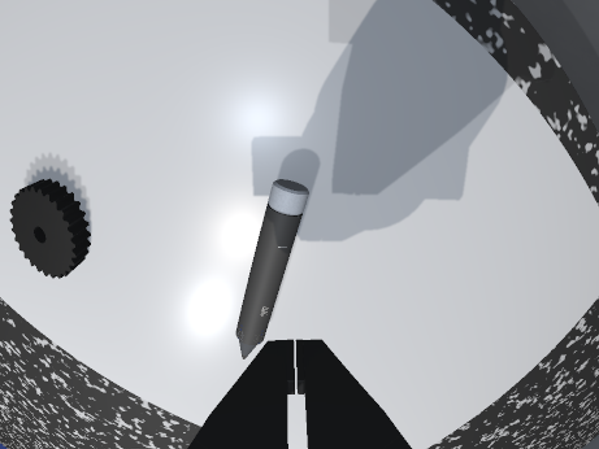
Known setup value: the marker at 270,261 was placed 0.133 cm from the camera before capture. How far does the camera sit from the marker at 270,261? I think there's been a mix-up: it looks like 0.133 m, not 0.133 cm.
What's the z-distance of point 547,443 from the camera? Point 547,443 sits about 0.277 m away.
